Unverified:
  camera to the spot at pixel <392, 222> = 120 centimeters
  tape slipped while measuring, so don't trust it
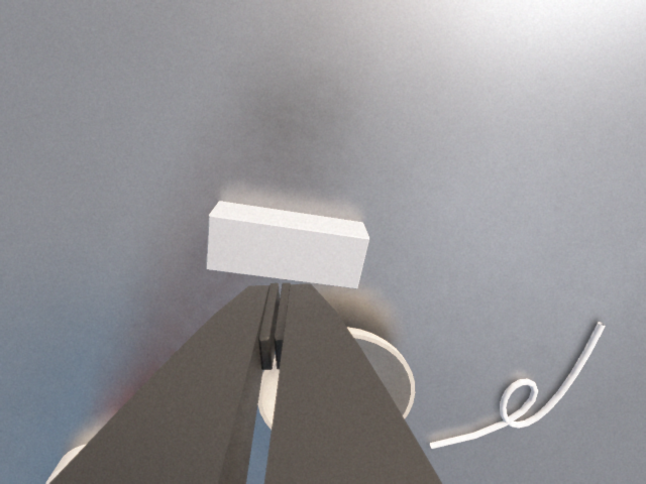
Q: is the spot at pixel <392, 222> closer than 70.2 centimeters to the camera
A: Yep
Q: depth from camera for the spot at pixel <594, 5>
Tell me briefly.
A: The camera sees the spot at pixel <594, 5> at a depth of 19.3 centimeters.
